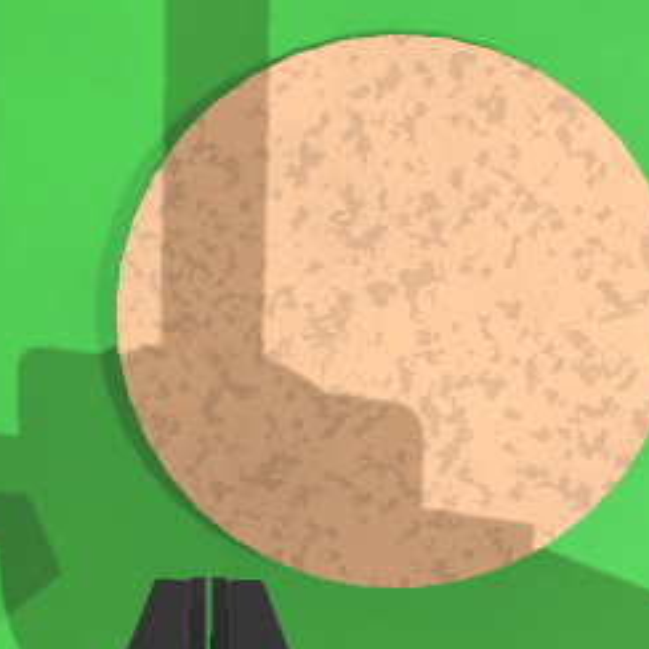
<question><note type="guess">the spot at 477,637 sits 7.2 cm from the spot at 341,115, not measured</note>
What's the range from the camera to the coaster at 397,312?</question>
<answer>15.9 cm</answer>
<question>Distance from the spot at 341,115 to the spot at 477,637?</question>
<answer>8.9 cm</answer>
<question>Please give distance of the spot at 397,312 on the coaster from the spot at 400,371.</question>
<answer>1 cm</answer>
